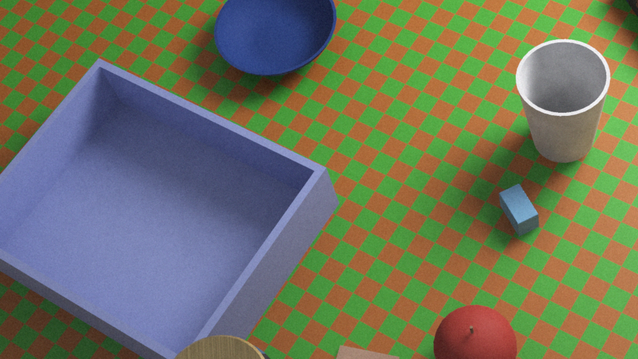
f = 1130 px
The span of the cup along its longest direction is 109 millimetres.
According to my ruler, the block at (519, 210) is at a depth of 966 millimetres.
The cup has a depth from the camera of 1011 millimetres.
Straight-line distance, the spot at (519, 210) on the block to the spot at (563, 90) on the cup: 123 millimetres.
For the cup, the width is 73 millimetres.
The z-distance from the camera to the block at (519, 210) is 966 millimetres.
